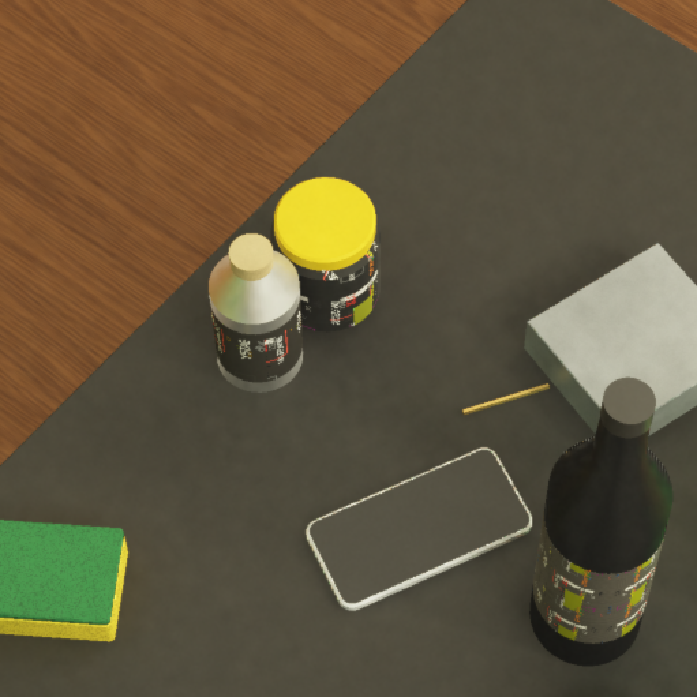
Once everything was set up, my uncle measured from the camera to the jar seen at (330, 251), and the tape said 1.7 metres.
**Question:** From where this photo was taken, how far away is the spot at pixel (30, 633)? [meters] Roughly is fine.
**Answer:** 1.7 metres

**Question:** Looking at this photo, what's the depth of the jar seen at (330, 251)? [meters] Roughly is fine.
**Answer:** 1.7 metres

